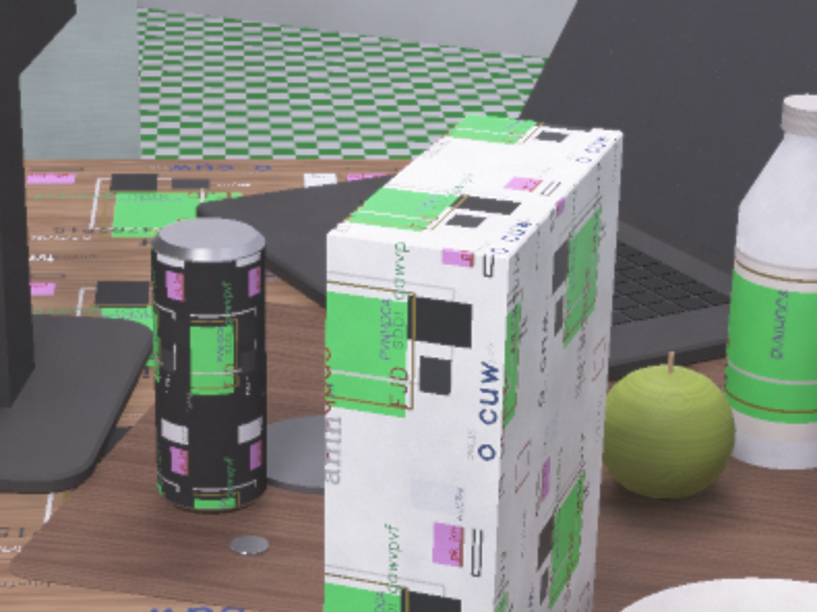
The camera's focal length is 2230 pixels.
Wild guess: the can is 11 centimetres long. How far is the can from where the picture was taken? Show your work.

Physical span ≈ 14.0 cm
Opposite edges: (208, 218), (208, 513)
Apparent span = 513 - 218 = 295 px
Depth = focal length * physical span / apparent span = 2230 * 14.0 / 295 = 105.8 cm
